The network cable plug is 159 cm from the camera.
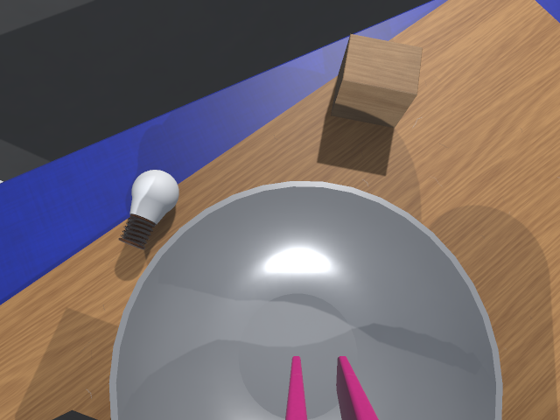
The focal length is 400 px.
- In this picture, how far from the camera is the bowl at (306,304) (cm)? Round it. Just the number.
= 24
